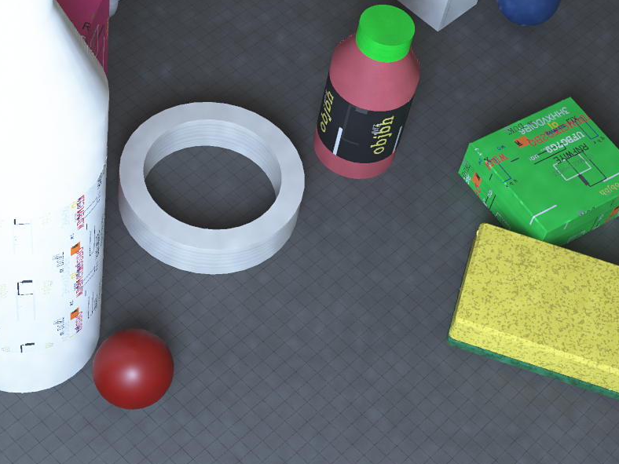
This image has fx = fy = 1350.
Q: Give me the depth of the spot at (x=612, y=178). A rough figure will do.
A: around 77 cm
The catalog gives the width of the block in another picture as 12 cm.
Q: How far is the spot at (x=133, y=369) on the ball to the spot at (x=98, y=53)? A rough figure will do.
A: around 15 cm
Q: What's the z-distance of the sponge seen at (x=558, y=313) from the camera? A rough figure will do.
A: around 72 cm
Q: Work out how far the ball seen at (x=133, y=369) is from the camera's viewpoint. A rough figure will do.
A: around 65 cm
